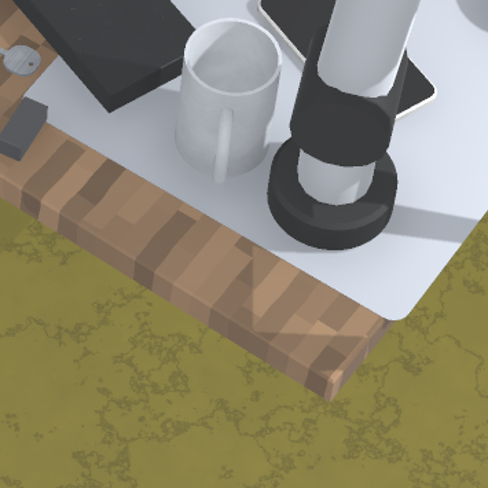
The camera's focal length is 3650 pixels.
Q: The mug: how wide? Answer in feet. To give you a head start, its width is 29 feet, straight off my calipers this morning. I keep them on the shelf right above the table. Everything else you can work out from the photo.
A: I think there's been a mix-up: it looks like 0.2 feet, not 29 feet.
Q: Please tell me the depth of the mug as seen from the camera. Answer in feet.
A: 9 feet
